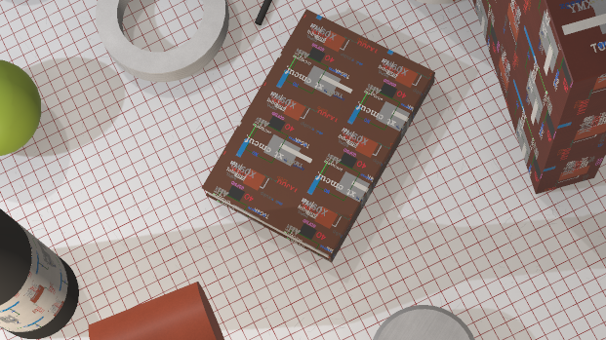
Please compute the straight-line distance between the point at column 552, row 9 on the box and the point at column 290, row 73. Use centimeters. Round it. 33 cm
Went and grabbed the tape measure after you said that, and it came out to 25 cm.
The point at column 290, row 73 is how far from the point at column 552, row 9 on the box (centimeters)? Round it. 25 cm
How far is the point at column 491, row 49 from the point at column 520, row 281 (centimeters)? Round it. 15 cm
